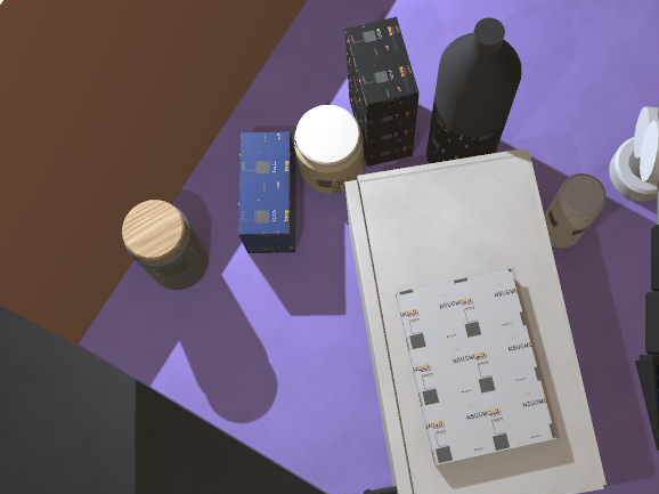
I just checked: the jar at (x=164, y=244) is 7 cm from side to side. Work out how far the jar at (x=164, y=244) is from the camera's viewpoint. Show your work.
Real span = 7.0 cm, as given
Endpoints: (143, 267), (189, 221)
Apparent span = √((189 - 143)² + (267 - 221)²) = 65 px
Focal length ≈ 890 px
Depth = focal length · real span / apparent span = 890 · 7.0 / 65 = 95.8 cm
